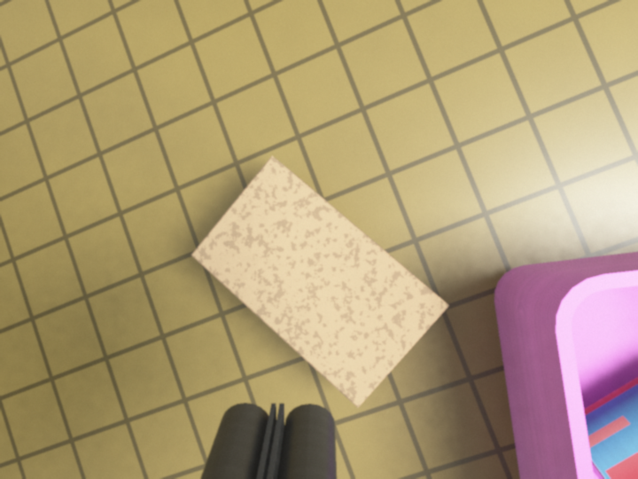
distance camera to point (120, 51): 26.7 cm
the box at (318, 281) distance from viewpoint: 20.1 cm
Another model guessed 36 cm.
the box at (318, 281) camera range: 20.1 cm
